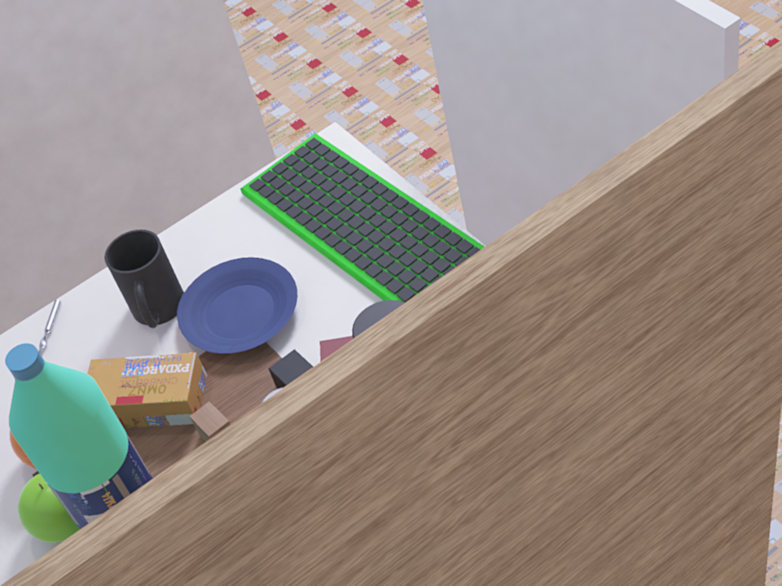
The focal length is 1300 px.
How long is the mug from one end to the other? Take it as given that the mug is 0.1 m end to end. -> 0.1 m
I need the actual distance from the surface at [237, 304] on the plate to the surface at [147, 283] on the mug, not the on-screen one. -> 0.1 m
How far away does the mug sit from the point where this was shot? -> 1.3 m
